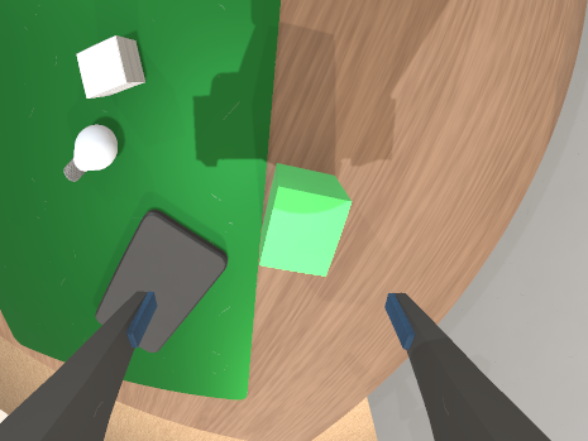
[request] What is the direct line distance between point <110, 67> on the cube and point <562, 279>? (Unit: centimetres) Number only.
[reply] 50.3
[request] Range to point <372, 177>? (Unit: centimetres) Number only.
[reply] 20.6
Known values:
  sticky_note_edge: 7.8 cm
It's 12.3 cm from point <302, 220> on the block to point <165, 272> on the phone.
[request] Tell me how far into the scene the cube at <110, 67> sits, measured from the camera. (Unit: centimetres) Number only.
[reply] 13.3
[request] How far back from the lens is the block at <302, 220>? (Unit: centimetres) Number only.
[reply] 16.4
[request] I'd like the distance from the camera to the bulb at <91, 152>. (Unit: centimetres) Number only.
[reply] 15.3
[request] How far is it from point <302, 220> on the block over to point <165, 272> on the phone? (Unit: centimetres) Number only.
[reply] 12.3
